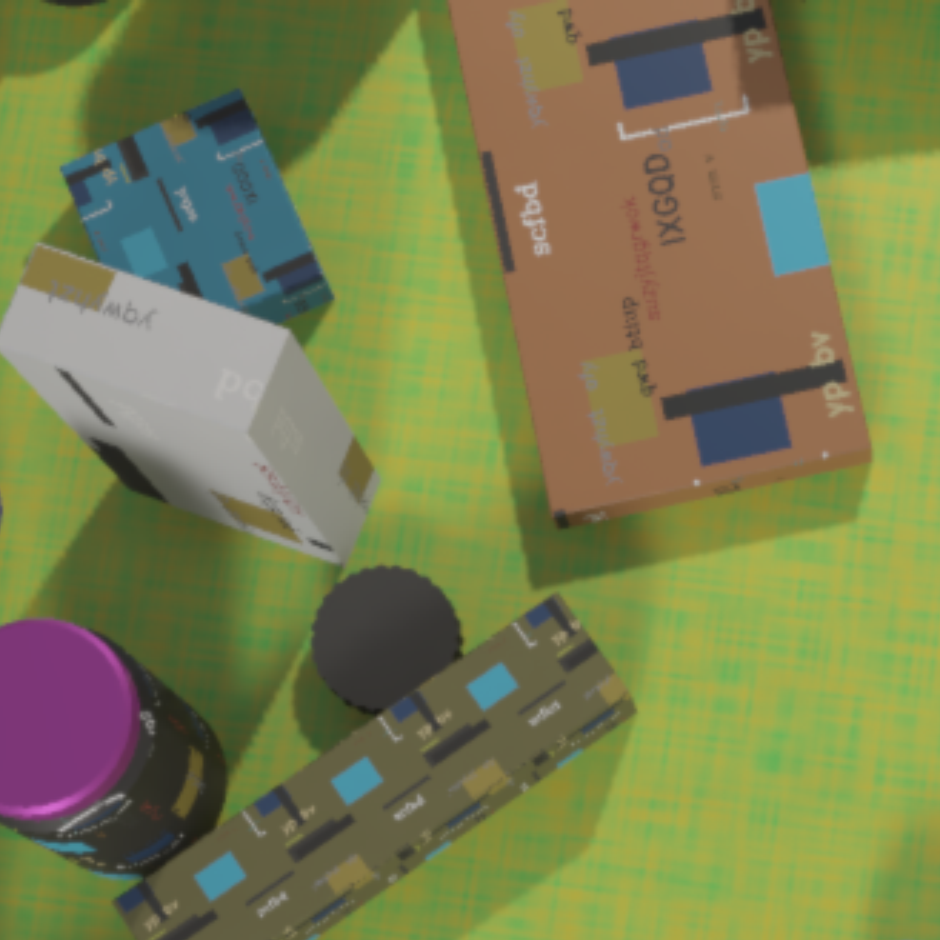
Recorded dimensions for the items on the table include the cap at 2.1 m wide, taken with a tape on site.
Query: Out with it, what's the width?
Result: That 2.1 m doesn't fit this picture. I'd estimate 2.1 in.
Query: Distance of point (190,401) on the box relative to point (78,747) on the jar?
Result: Around 4.6 in
